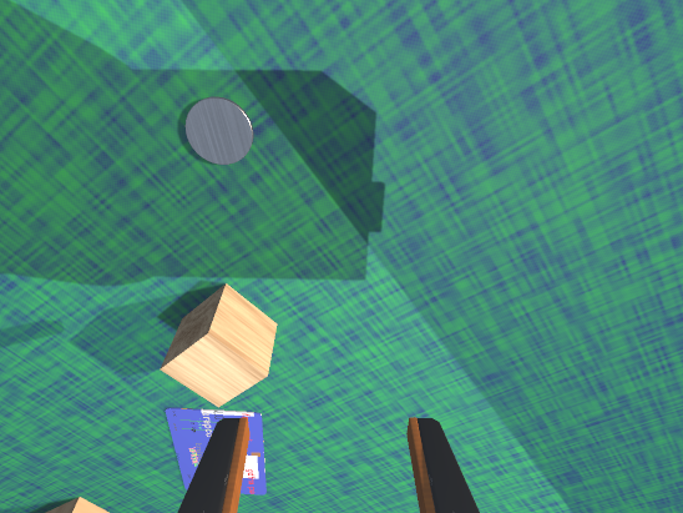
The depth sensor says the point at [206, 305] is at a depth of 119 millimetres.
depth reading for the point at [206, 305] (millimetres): 119
